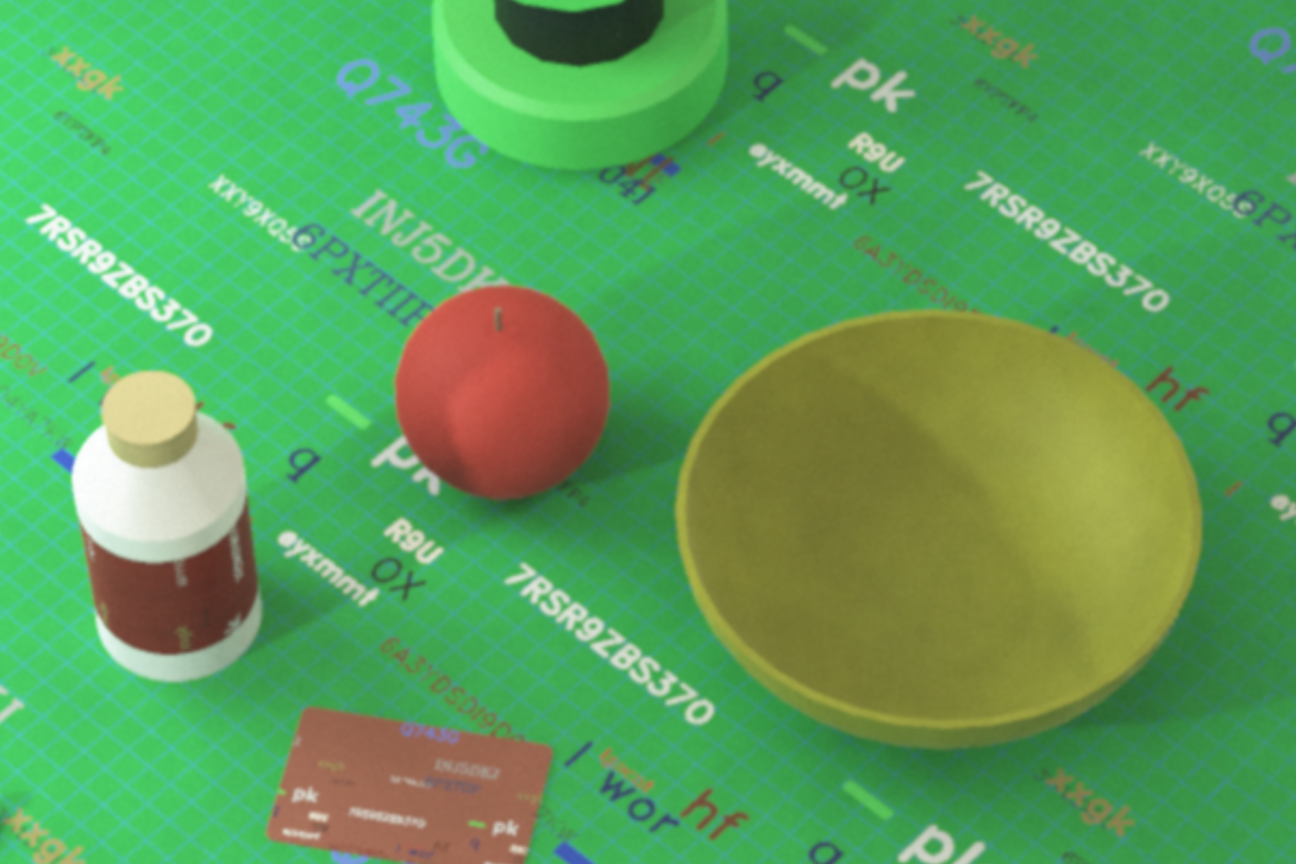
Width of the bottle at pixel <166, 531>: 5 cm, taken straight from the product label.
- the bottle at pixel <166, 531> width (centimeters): 5
